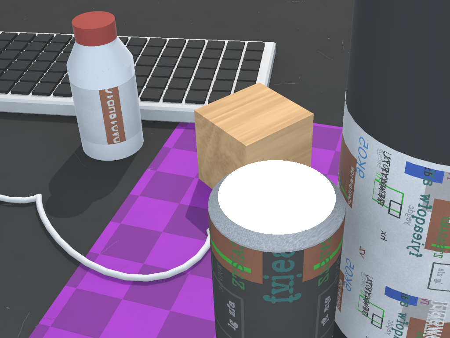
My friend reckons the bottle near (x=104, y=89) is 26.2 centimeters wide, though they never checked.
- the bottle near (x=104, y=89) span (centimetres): 11.1
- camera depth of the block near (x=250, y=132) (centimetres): 42.3
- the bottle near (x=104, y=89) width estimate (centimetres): 4.7
